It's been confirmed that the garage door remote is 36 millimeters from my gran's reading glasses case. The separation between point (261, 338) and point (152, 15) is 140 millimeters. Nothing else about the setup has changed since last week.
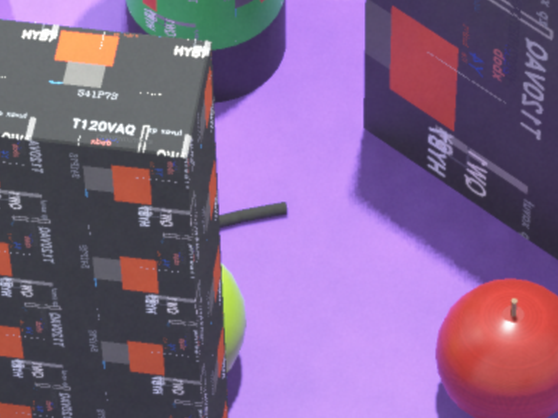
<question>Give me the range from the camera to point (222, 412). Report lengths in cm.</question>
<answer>About 115.7 cm</answer>
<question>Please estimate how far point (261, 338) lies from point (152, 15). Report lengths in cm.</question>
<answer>14 cm</answer>
